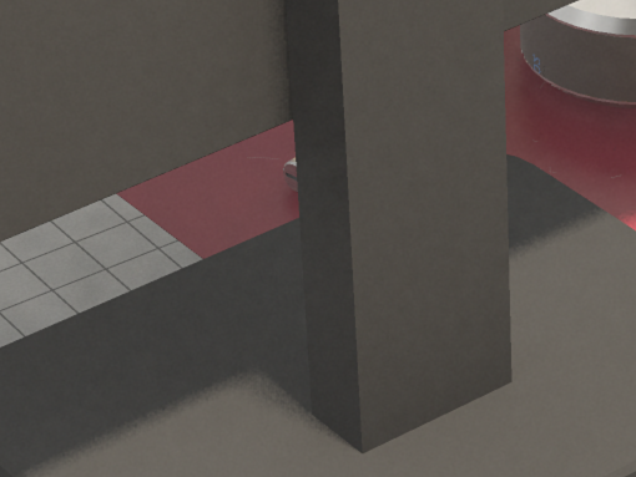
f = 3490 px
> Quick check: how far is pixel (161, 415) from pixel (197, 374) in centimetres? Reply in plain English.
I'd say 2 centimetres.
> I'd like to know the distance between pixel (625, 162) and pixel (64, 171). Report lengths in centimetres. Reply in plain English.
It comes to 28 centimetres.
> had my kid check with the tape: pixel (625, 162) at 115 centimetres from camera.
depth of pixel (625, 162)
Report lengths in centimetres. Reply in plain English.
Depth: 115 centimetres.
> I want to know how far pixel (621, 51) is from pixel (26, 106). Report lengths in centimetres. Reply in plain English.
Straight line: 31 centimetres.
